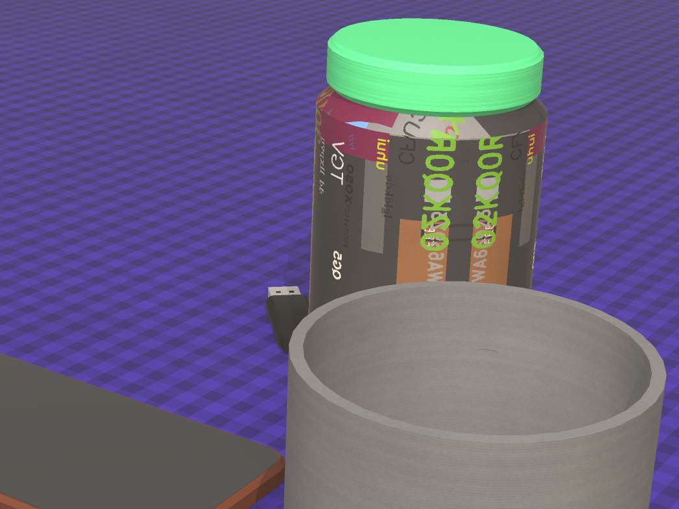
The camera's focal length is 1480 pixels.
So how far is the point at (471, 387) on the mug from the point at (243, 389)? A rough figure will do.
~17 cm

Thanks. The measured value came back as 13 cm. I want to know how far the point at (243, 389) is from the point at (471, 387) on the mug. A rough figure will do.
13 cm

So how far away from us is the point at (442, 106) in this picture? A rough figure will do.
~32 cm

